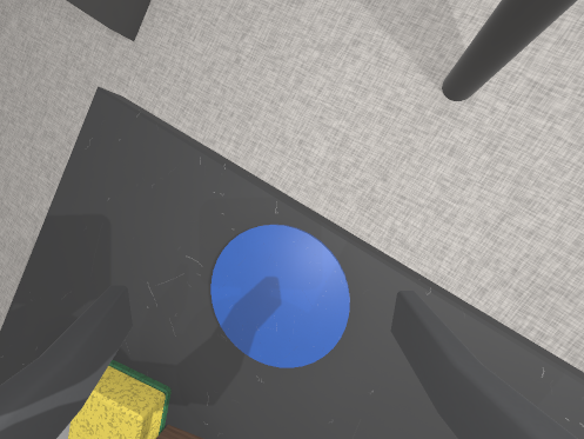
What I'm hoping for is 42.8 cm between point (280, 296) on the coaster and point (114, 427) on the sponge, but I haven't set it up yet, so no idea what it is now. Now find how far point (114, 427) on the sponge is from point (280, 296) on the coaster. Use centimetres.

14 cm

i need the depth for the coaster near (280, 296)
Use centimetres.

19.3 cm

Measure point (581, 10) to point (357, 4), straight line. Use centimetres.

57.6 cm

